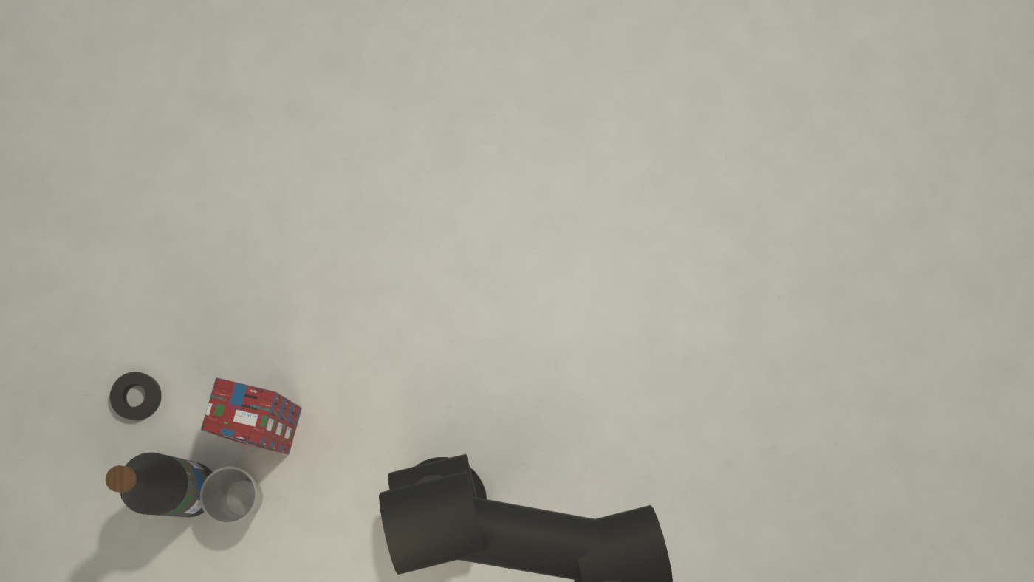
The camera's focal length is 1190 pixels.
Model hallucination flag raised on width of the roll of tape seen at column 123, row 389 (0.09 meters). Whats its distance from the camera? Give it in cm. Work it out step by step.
Actual span ≈ 7.1 cm
Endpoints: (110, 395), (161, 395)
Apparent span = 161 − 110 = 51 px
Depth = focal length × actual span ÷ apparent span = 1190 × 7.1 ÷ 51 = 165.7 cm
